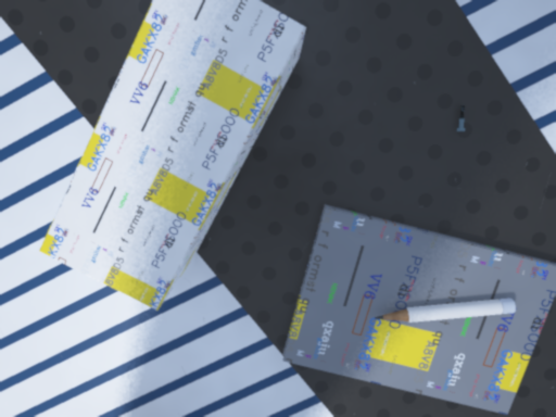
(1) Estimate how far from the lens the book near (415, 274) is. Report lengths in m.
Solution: Around 0.303 m.
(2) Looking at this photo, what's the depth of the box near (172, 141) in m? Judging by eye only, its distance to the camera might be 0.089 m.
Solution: Around 0.206 m.
